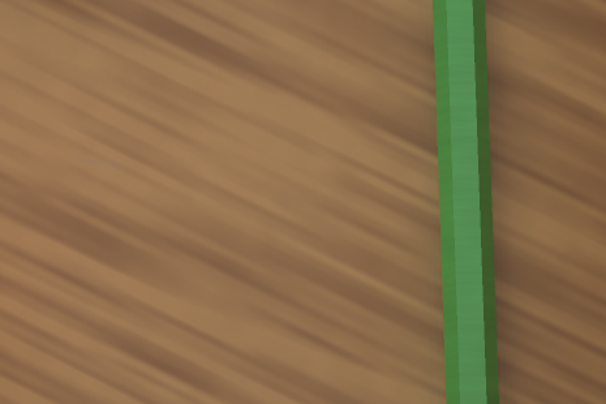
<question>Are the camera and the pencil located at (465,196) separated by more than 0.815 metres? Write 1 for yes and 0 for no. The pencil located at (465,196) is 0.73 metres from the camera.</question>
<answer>0</answer>
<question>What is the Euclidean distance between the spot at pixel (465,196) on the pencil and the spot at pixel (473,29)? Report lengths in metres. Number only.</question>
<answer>0.029</answer>
